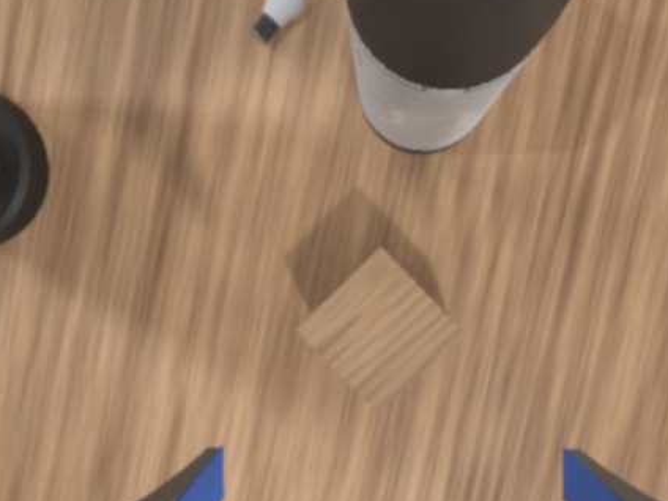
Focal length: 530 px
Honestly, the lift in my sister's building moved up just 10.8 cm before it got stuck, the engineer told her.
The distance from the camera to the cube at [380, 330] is 24.2 cm.
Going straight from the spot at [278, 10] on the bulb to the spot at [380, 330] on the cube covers 17.2 cm.
